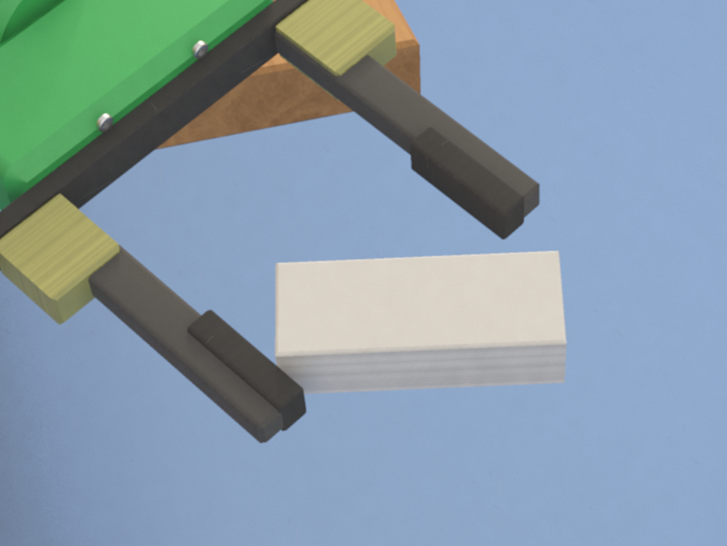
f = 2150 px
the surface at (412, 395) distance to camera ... 1796mm
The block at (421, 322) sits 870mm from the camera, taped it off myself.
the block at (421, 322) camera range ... 870mm
